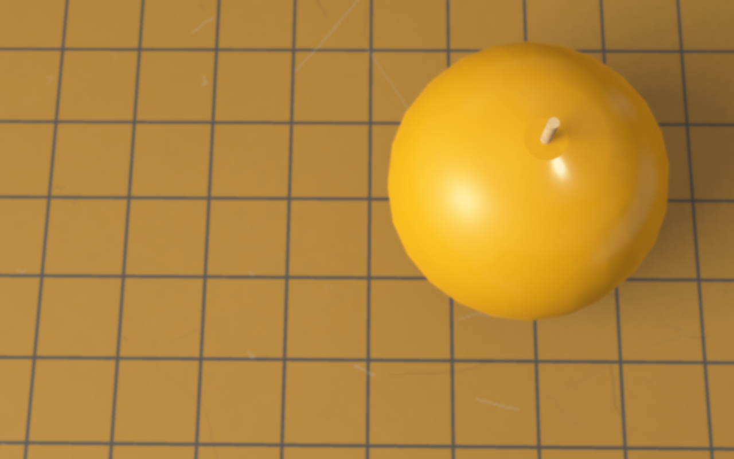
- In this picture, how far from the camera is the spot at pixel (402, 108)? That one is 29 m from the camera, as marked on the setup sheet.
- It looks closer to 29.4 centimeters, so I'd double-check that 29 m.
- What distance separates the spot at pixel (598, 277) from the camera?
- 23.3 centimeters
